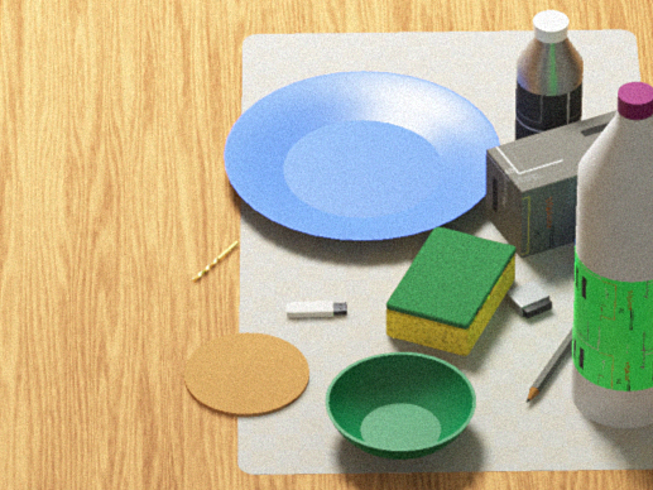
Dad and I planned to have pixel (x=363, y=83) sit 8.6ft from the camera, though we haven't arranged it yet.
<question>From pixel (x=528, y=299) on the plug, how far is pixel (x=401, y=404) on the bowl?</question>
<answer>Roughly 0.5ft in a straight line.</answer>
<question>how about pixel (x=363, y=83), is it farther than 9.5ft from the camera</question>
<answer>yes</answer>
